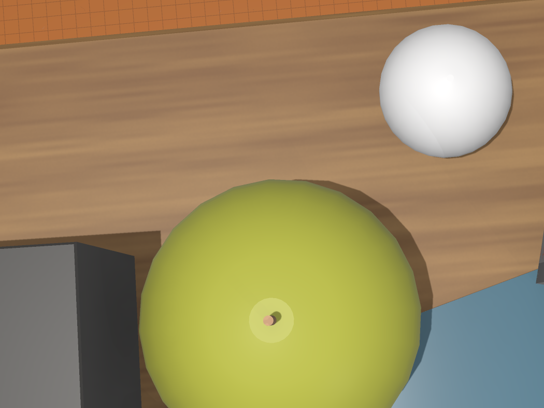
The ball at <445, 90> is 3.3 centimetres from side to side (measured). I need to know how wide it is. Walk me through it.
Physical size = 3.3 cm (as stated)
No estimate is needed, so the answer is 3.3 cm.
